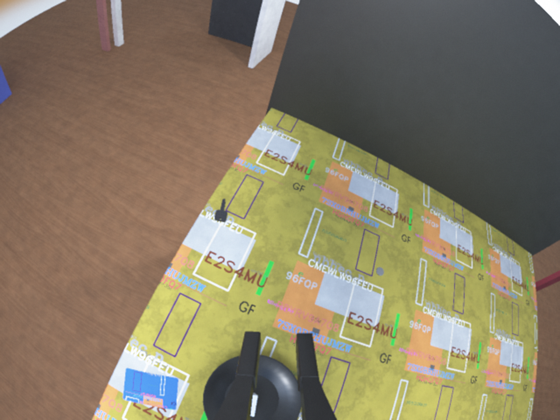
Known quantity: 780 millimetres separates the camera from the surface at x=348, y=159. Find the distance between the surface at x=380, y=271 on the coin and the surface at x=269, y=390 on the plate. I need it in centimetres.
~36.4 cm.
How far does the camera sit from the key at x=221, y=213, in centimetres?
~59.1 cm.
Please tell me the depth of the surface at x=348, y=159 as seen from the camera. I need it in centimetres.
78 cm.
